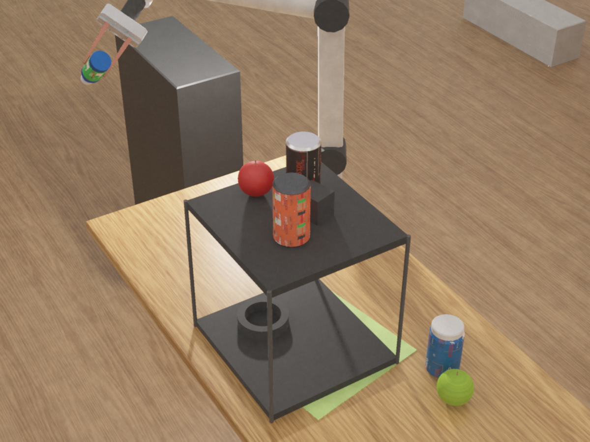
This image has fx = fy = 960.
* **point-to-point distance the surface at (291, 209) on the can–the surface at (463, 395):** 0.5 metres
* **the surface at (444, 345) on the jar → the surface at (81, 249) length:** 2.15 metres
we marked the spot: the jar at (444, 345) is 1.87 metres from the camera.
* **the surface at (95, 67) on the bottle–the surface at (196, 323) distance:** 0.62 metres
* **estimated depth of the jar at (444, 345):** 1.87 metres
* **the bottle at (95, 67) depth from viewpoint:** 2.15 metres
